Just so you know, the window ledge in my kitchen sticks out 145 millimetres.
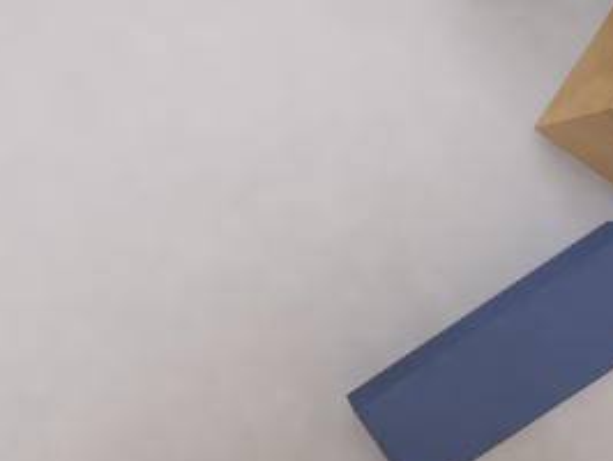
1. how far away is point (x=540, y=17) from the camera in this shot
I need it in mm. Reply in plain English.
Point (x=540, y=17) is at a depth of 164 millimetres.
